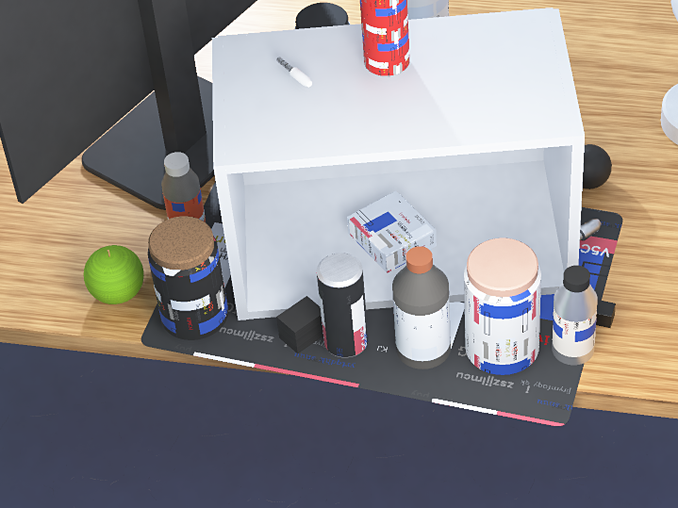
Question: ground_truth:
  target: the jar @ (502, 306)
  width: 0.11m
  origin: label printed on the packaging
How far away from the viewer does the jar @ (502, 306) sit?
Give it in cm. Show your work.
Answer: True size = 11.0 cm (your figure)
Edges: (465, 306), (539, 306)
Apparent size = 539 - 465 = 74 px
Focal length ~ 1850 px
Depth = focal length * true size / apparent size = 1850 * 11.0 / 74 = 275.0 cm
